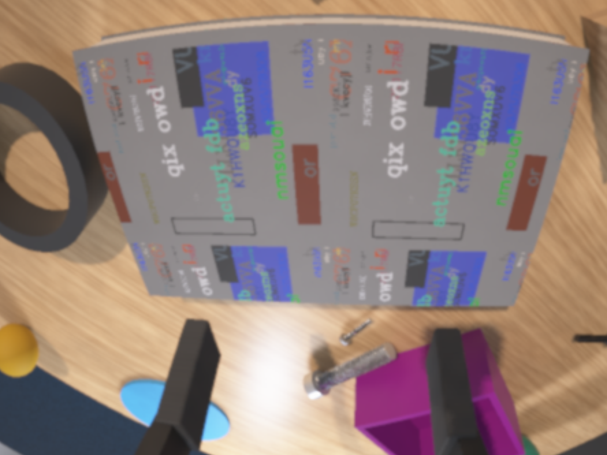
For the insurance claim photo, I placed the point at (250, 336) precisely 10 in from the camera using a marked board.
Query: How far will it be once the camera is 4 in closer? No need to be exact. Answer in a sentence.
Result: It works out to 6 in.
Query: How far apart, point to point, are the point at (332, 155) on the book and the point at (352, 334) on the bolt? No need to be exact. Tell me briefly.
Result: Straight line: 5 in.
